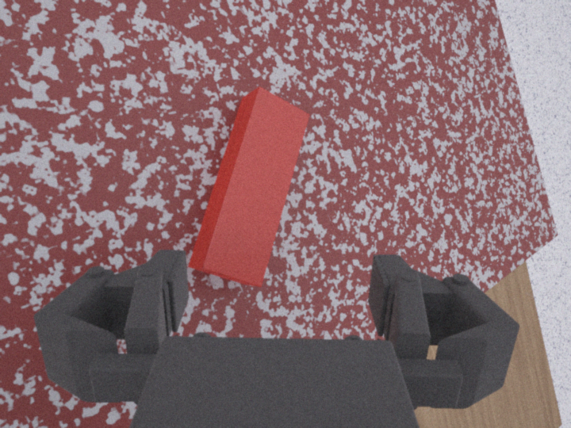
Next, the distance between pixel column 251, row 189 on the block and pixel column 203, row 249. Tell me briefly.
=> About 1.2 inches apart.
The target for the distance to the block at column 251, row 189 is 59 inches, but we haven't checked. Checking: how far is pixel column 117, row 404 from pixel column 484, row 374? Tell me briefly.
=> Around 4.9 inches, point to point.
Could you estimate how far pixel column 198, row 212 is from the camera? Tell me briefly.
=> It's about 7.2 inches away.
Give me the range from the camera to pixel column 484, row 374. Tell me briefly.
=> About 4.5 inches from the camera.
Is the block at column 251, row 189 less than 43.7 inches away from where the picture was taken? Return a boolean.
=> True
